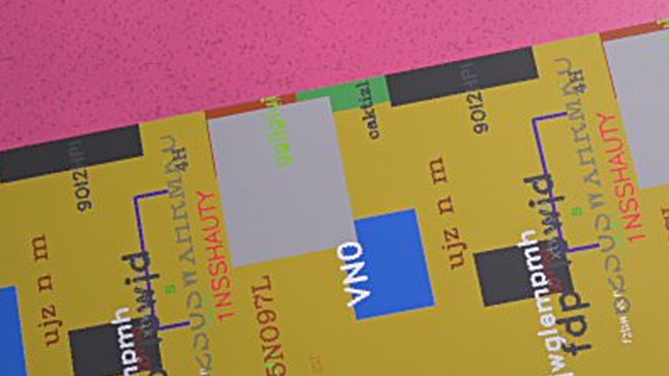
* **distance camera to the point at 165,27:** 18.9 centimetres.
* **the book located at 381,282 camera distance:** 16.9 centimetres.
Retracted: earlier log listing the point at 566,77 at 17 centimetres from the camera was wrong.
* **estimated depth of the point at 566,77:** 17.3 centimetres.
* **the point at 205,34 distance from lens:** 18.9 centimetres.
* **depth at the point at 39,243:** 17.2 centimetres.
